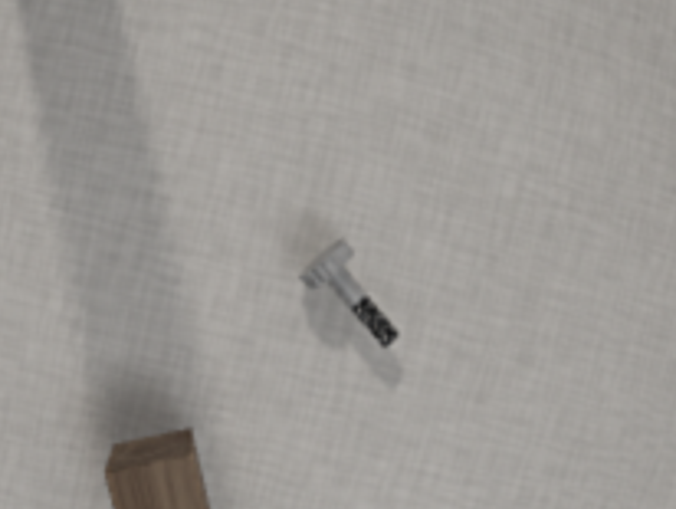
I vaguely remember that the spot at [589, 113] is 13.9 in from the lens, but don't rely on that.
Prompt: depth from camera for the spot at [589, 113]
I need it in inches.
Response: Along the camera's viewing axis, the spot at [589, 113] is 17.2 in out.

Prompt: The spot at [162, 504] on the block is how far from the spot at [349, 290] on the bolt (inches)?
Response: The distance from the spot at [349, 290] on the bolt to the spot at [162, 504] on the block is 5.2 in.

